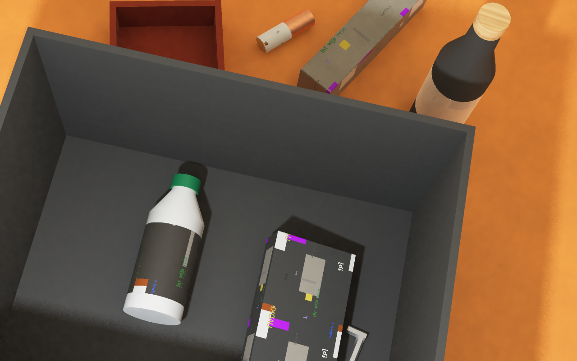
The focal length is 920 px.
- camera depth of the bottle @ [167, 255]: 90.3cm
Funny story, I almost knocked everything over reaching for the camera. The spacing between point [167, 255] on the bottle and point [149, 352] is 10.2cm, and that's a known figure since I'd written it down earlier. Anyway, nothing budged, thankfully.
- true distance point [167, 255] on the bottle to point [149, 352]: 10.2cm
